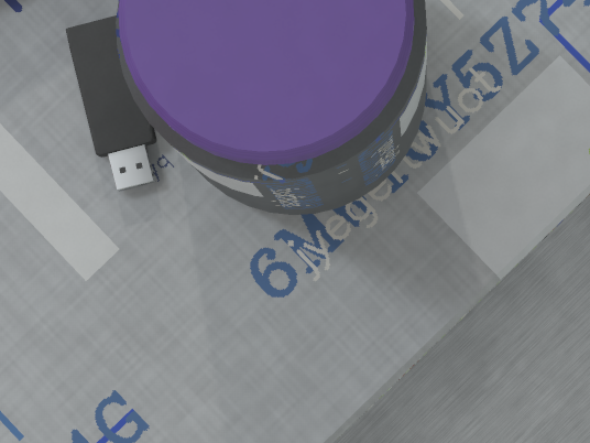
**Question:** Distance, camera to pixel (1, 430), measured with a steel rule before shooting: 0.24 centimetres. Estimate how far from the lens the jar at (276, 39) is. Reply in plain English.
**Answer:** I'd estimate 53.5 centimetres.

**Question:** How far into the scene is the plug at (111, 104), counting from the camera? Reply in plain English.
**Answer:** Roughly 66.5 centimetres.

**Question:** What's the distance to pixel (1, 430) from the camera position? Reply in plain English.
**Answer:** It looks closer to 66.7 centimetres, so I'd double-check that 0.24 centimetres.

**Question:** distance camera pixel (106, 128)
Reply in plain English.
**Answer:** Depth: 66.4 centimetres.

